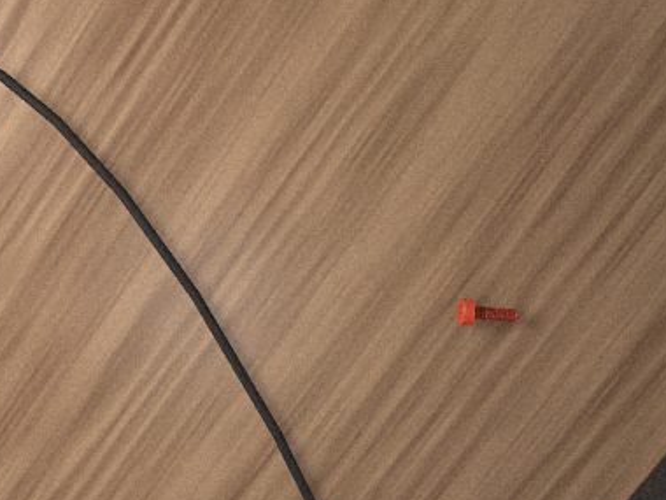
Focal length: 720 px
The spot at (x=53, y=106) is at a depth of 12 inches.
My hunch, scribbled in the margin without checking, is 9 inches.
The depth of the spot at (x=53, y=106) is 12 inches.
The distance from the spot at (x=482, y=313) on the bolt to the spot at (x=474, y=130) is 3.1 inches.
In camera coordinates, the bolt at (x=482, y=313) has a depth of 12.5 inches.
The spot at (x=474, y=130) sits 12.5 inches from the camera.
